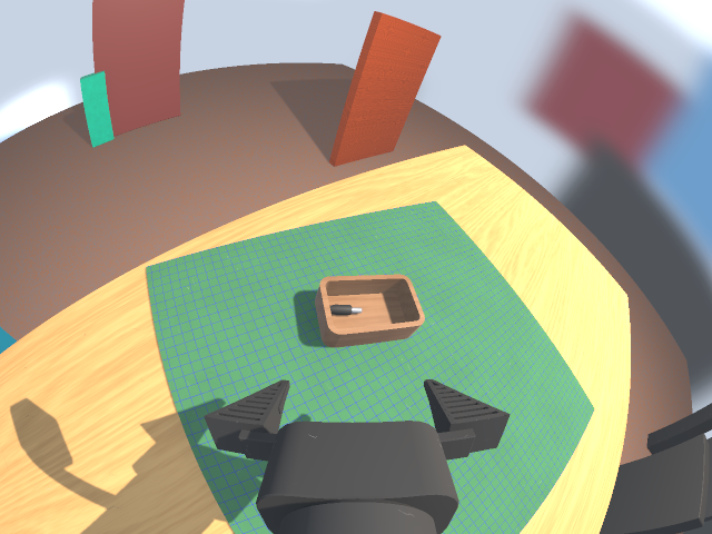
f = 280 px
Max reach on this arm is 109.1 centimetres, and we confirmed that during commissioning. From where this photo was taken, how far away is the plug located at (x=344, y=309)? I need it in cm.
26.9 centimetres

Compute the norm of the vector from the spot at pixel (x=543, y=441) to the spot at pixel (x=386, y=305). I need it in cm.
25.3 centimetres

